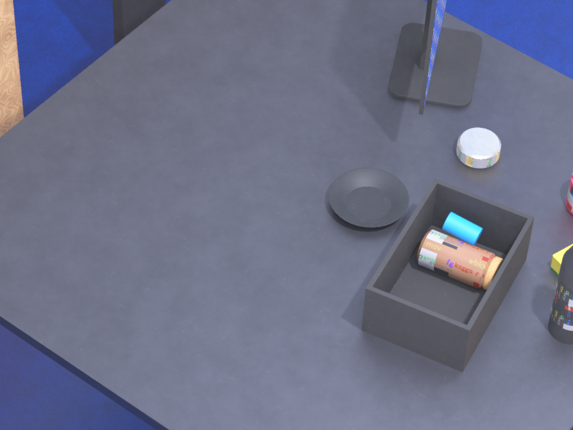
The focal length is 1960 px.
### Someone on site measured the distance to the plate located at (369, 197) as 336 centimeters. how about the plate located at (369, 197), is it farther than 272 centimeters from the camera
Yes

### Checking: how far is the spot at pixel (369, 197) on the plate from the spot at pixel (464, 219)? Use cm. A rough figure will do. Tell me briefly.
It comes to 21 centimeters.

